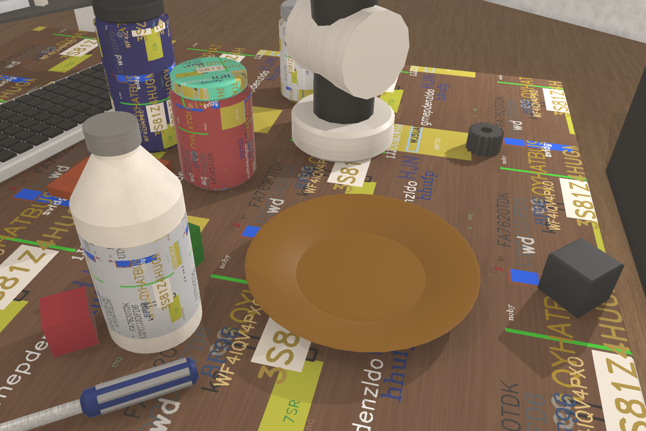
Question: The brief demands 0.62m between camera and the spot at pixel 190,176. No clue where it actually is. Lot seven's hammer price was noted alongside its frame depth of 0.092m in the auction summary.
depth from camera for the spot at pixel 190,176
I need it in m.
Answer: 0.534 m

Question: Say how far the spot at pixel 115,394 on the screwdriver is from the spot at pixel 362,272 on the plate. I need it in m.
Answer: 0.201 m

